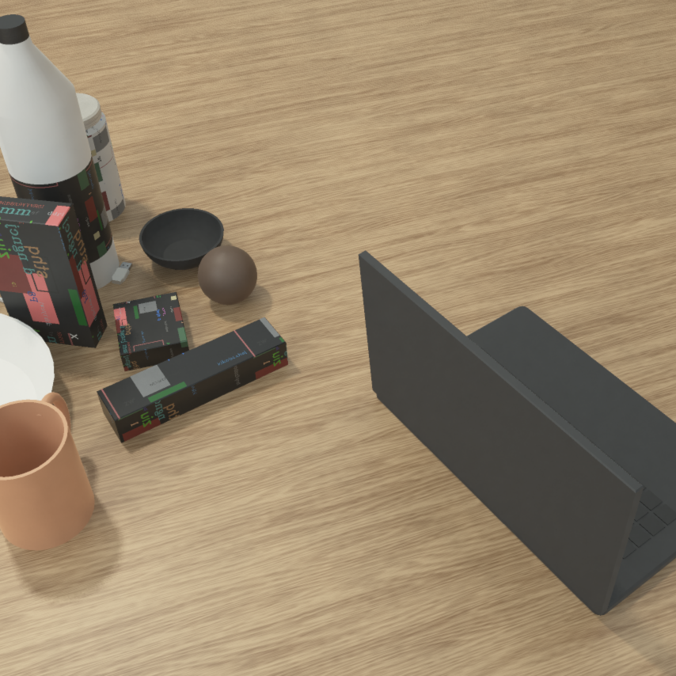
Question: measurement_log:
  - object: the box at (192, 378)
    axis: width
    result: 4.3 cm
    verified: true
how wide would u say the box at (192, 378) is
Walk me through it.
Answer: Actual size ≈ 4.3 cm (as stated)
So the width is 4.3 cm.
